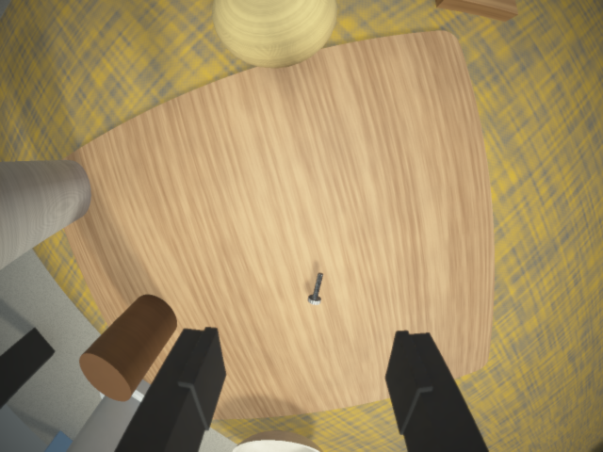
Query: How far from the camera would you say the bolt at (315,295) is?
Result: 20.1 cm or so.
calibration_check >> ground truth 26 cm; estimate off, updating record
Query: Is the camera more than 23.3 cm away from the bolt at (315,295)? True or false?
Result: True
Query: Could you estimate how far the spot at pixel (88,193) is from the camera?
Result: Depth: 24.6 cm.
